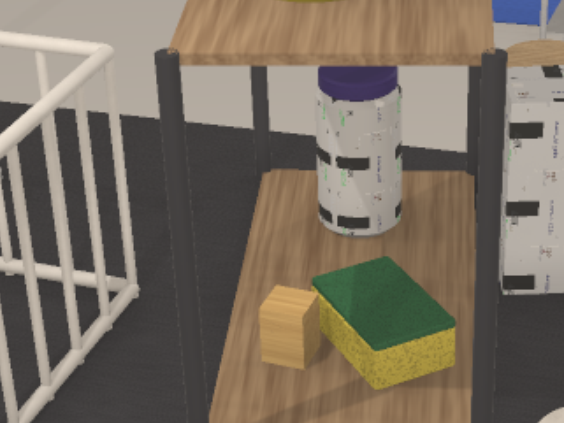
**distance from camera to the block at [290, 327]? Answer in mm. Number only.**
1052

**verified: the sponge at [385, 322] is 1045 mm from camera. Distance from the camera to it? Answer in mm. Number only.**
1045

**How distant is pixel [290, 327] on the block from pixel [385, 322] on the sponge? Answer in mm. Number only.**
65

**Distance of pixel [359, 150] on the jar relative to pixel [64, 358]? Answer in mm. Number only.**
278

